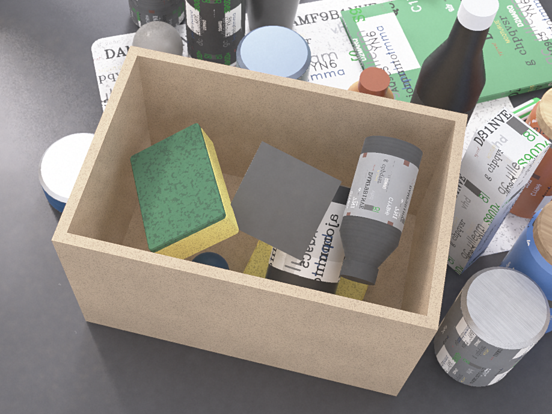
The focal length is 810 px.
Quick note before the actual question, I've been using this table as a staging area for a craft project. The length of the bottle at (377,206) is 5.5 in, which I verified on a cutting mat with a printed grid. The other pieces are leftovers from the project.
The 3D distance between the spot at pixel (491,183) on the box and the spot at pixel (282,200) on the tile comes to 7.8 in.
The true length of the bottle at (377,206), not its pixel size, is 5.5 in.
